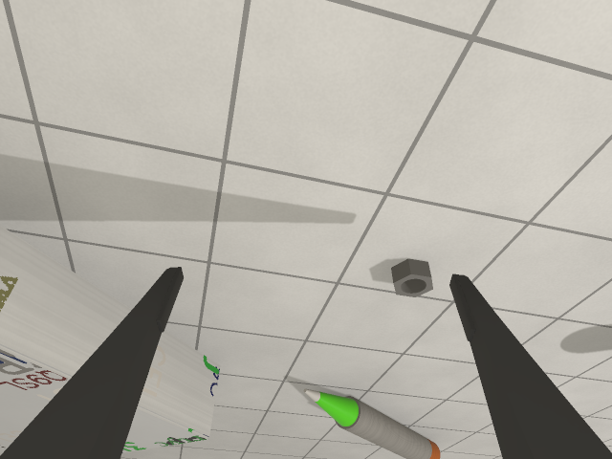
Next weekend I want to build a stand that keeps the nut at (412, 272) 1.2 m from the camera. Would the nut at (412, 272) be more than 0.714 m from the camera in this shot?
No.
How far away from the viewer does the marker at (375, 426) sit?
Approximately 0.241 m.
